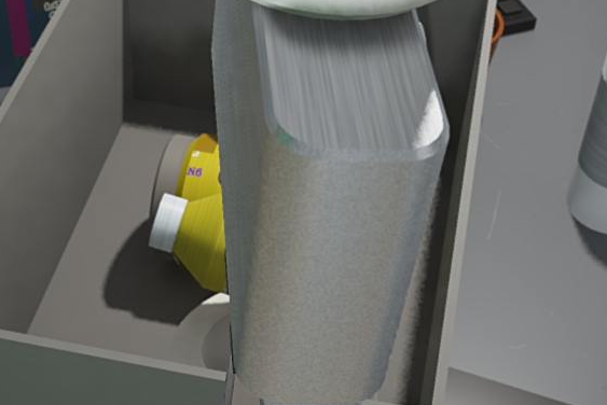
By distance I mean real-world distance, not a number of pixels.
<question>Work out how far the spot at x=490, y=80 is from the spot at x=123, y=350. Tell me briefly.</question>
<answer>Around 394 millimeters.</answer>
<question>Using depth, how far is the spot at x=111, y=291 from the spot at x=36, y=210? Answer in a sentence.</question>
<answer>My estimate is 84 millimeters.</answer>
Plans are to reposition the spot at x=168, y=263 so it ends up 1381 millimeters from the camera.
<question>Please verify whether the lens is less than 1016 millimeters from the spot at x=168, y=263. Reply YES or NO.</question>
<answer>YES</answer>
